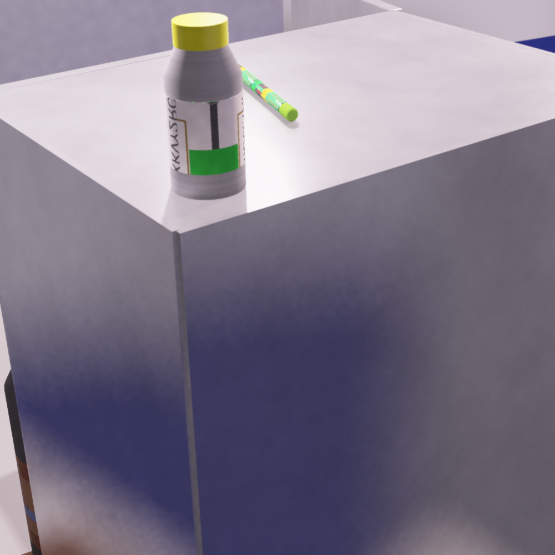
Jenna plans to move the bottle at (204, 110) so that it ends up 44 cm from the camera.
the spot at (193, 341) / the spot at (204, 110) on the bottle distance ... 13 cm
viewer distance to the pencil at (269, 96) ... 72 cm
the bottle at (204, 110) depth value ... 55 cm
